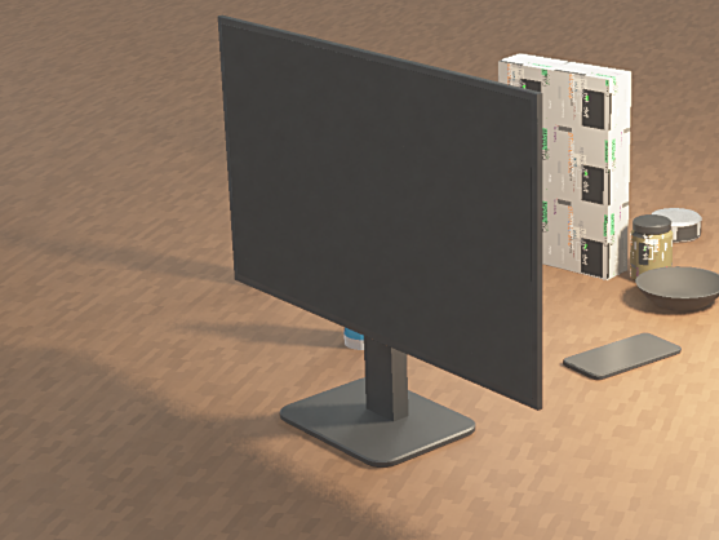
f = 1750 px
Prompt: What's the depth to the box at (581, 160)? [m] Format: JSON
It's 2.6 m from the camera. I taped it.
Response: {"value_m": 2.6}

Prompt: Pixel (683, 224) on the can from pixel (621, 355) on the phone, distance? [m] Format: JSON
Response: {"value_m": 0.49}

